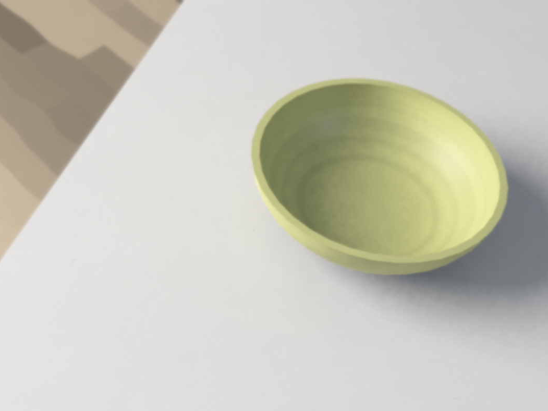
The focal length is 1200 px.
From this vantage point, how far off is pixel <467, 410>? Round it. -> 40 centimeters.
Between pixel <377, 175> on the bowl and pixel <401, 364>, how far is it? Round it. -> 9 centimeters.
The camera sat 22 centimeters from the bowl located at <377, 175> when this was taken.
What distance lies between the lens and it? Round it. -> 22 centimeters.
